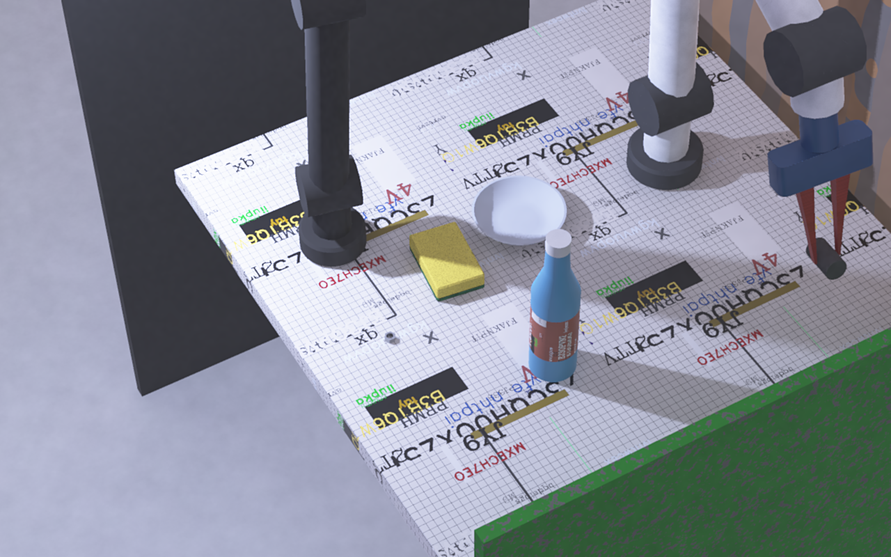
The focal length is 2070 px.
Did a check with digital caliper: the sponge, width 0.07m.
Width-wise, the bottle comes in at 0.06m.
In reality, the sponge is 0.07m wide.
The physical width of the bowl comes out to 0.12m.
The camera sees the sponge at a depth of 2.6m.
